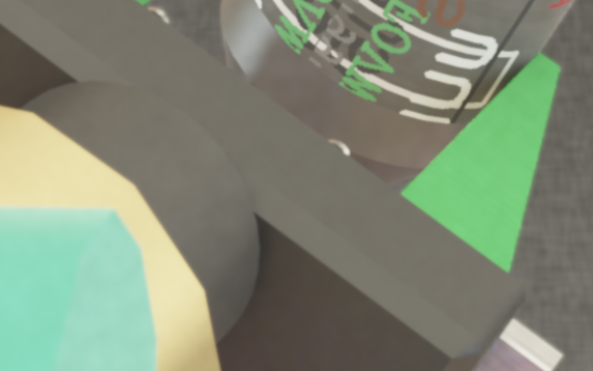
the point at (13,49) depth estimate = 38 centimeters
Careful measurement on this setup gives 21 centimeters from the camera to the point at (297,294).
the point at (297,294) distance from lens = 21 centimeters
